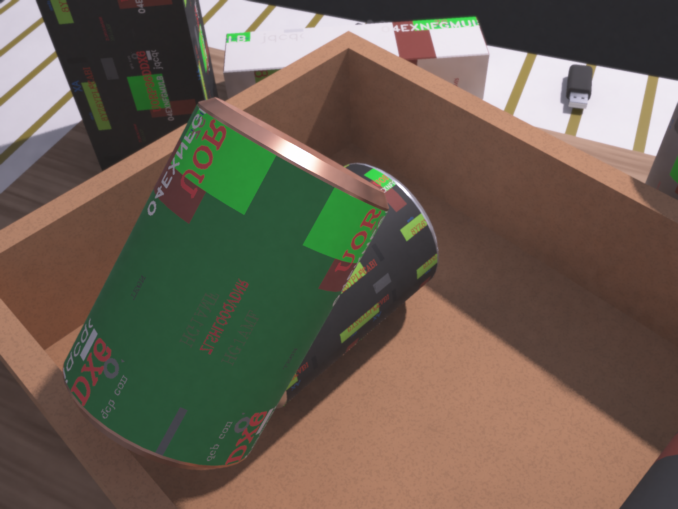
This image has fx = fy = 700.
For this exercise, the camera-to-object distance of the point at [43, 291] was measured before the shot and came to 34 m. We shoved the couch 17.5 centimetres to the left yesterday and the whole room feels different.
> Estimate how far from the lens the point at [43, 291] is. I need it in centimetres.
34 m can't be right. It looks like about 34.4 centimetres.
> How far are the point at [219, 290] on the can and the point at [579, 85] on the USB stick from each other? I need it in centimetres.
36.6 centimetres.
